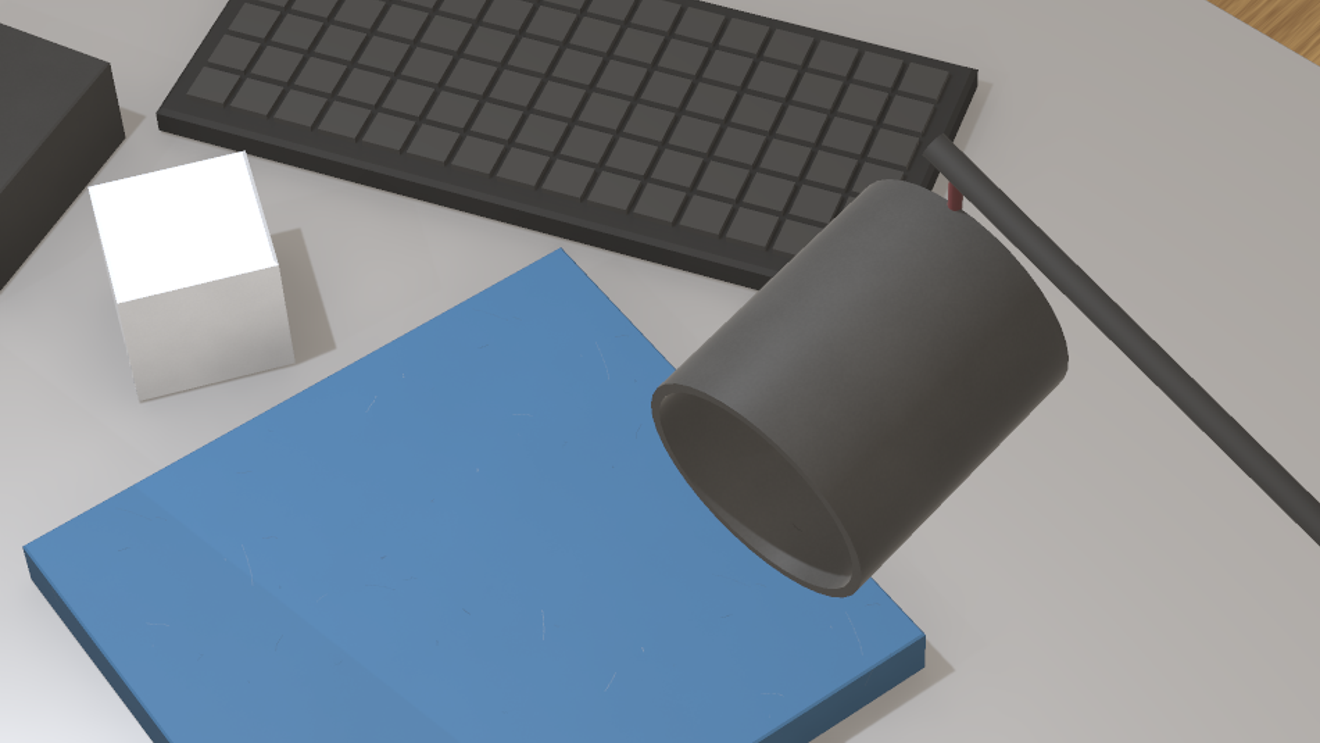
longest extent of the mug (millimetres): 109
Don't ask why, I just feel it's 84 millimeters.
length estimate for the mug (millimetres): 109
